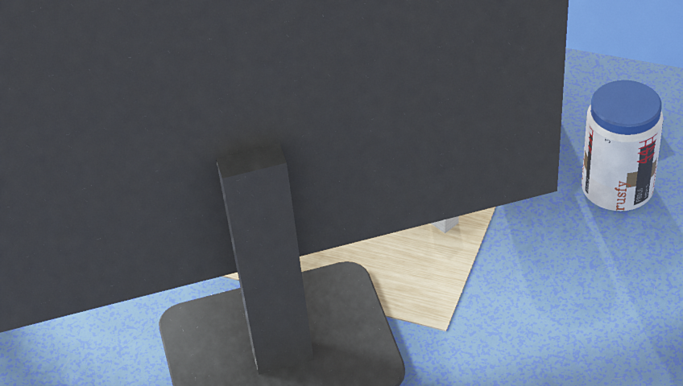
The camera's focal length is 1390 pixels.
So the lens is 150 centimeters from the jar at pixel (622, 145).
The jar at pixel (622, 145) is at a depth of 150 centimeters.
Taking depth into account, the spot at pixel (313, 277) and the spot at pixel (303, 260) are 3.9 centimeters apart.
